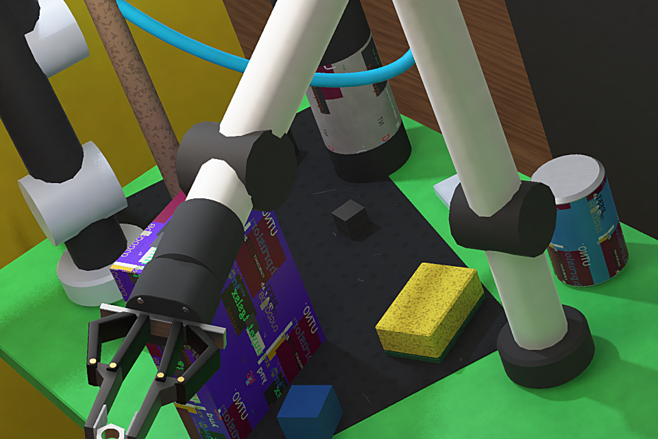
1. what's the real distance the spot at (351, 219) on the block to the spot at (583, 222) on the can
0.3 m
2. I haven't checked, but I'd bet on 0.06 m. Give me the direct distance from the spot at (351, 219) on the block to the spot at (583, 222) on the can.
0.3 m
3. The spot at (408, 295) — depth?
1.95 m
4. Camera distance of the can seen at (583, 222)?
1.89 m
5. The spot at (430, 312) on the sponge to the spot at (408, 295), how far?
0.04 m
